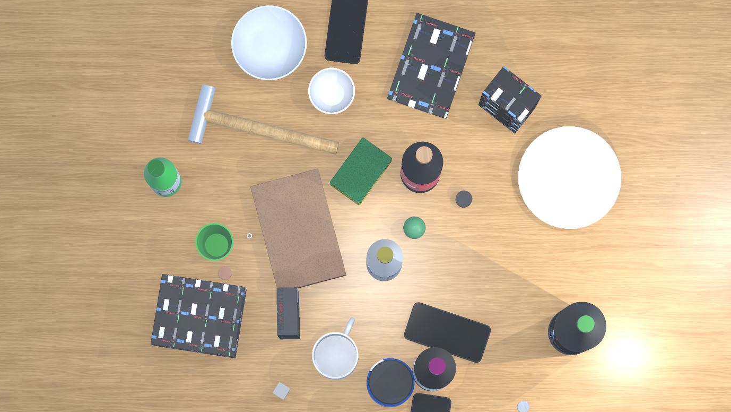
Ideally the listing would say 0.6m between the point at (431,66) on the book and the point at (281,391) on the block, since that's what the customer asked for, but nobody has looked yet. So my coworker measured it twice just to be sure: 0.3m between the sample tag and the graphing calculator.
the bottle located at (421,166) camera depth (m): 4.4
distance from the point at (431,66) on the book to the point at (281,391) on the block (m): 0.7
